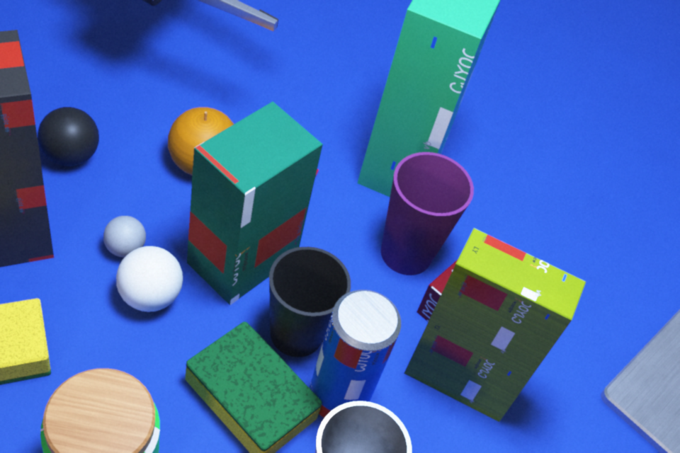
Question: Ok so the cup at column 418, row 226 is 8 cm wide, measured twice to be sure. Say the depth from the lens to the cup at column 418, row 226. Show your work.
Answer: Actual span ≈ 8.0 cm (given)
Opposite edges: (390, 194), (450, 232)
Apparent span = √((450 - 390)² + (232 - 194)²) = 71 px
Focal length ≈ 920 px
Depth = focal length × actual span / apparent span = 920 × 8.0 / 71 = 103.7 cm
